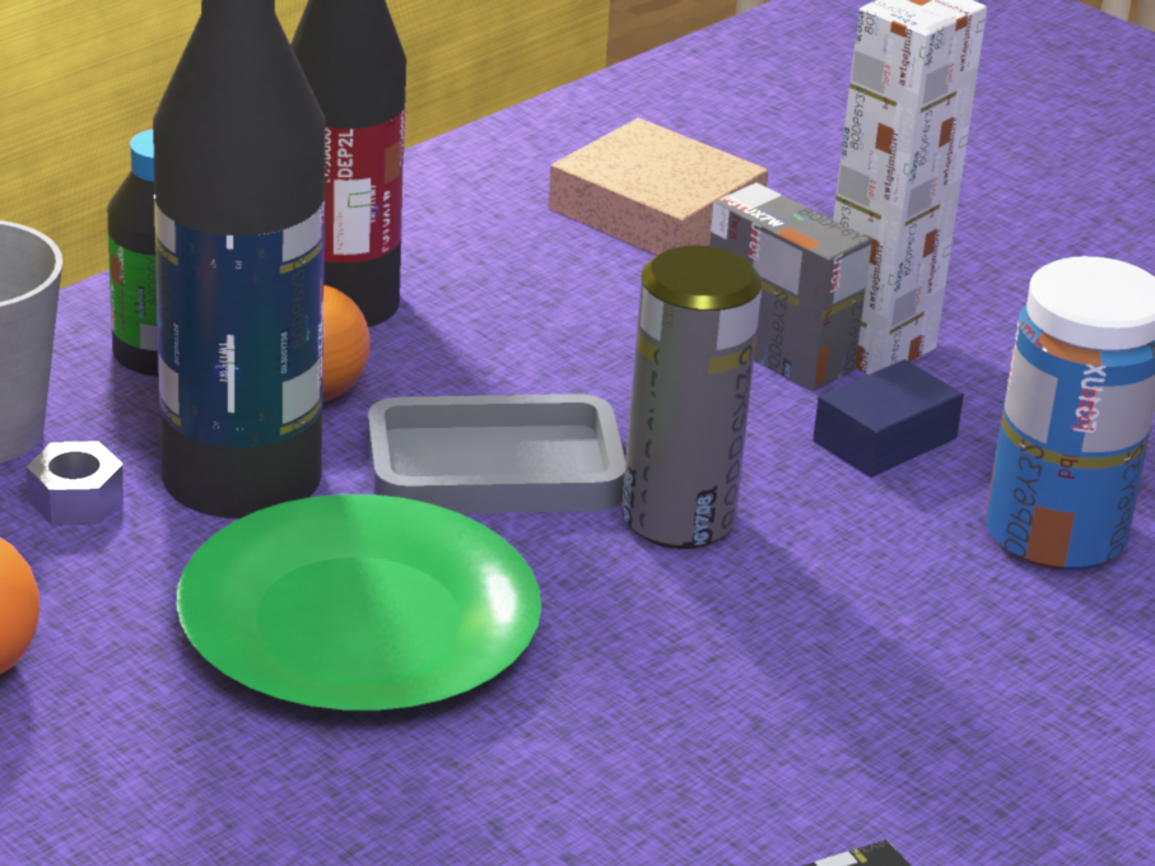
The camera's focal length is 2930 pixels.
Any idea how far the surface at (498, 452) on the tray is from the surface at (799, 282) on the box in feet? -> 0.6 feet
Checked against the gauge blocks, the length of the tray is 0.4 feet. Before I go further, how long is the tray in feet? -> 0.4 feet
